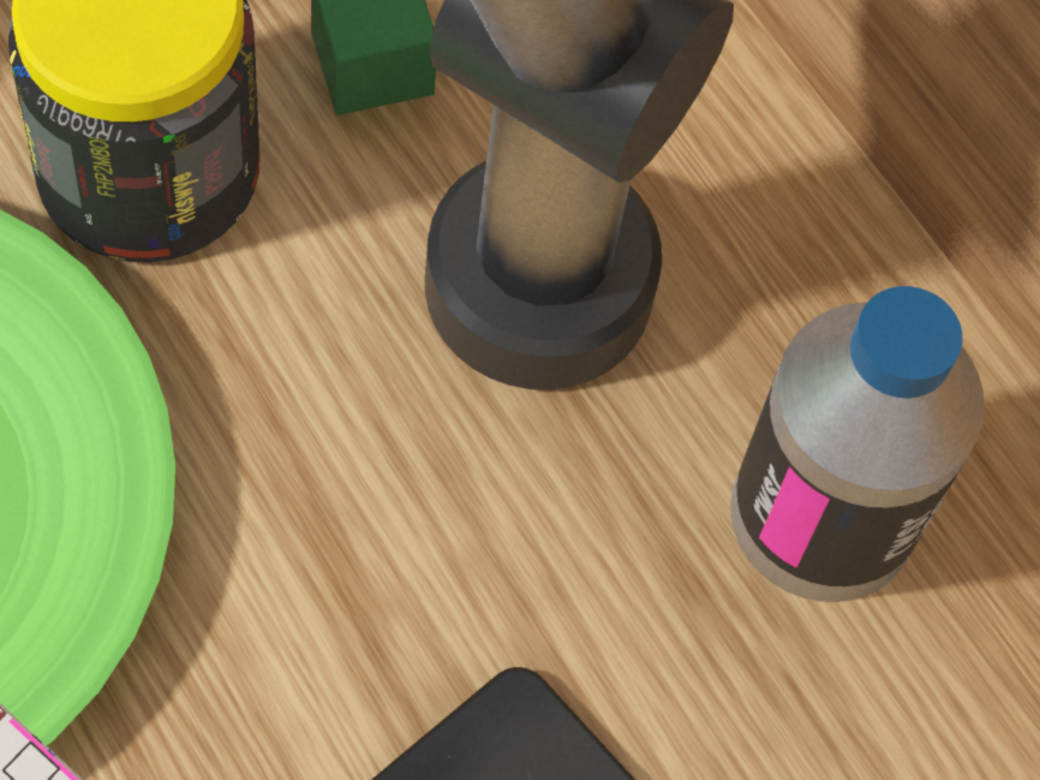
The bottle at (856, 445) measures 6.1 centimetres across.
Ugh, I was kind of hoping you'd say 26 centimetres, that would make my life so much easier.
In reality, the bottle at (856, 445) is 6.1 centimetres wide.
